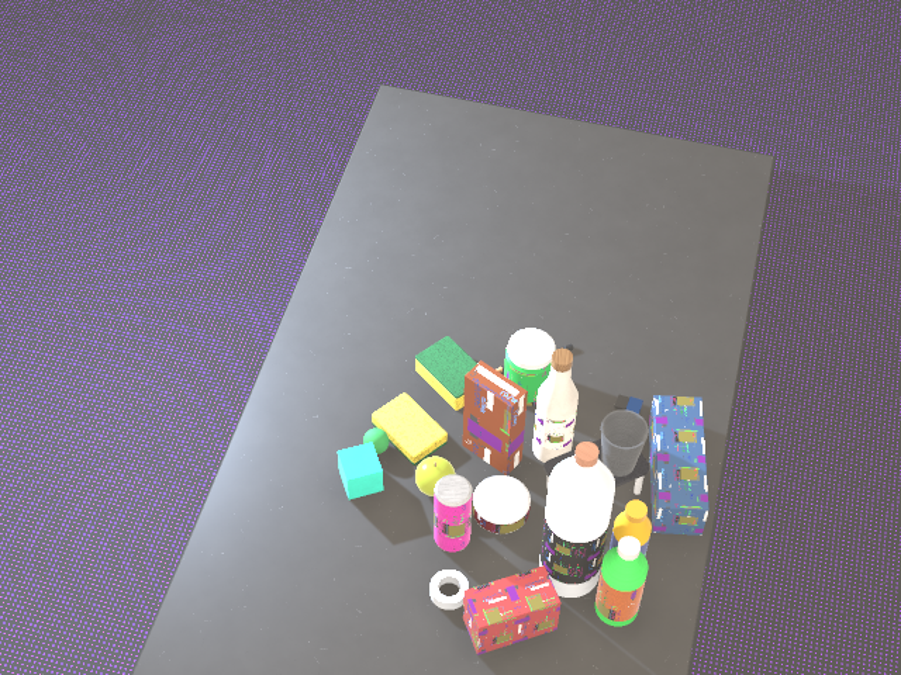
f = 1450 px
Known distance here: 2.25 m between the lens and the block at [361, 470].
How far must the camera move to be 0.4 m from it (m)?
That would be 1.85 m.
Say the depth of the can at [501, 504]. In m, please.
Depth: 2.24 m.
